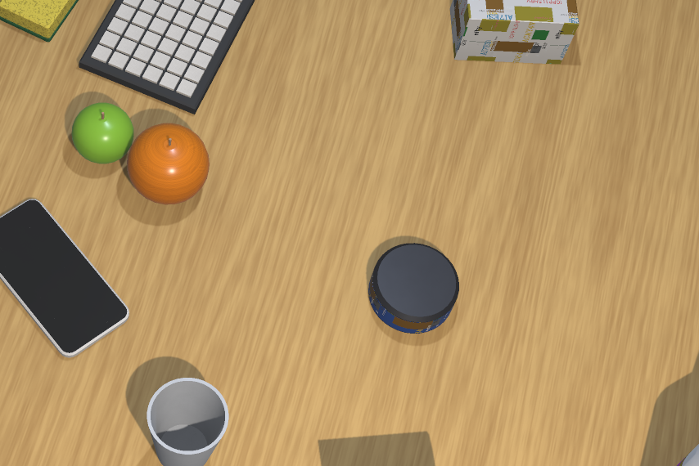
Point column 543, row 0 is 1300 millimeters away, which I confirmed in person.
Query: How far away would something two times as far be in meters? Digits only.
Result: 2.6
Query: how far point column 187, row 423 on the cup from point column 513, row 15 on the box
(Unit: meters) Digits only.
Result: 0.44
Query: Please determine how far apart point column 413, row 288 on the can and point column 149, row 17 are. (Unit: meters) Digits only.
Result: 0.33
